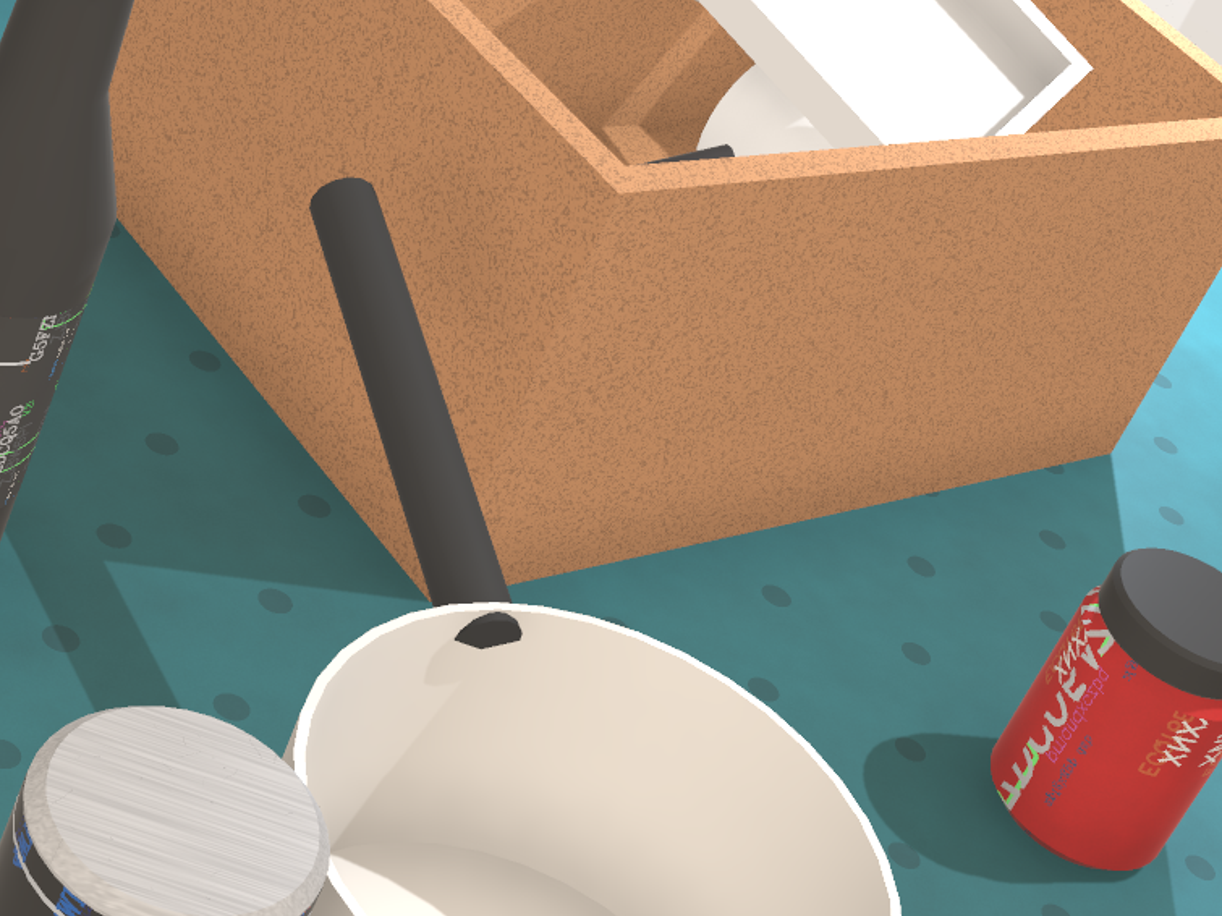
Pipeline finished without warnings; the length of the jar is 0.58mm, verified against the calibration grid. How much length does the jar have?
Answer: That 0.58mm doesn't fit this picture. I'd estimate 110mm.
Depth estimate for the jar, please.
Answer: 914mm.
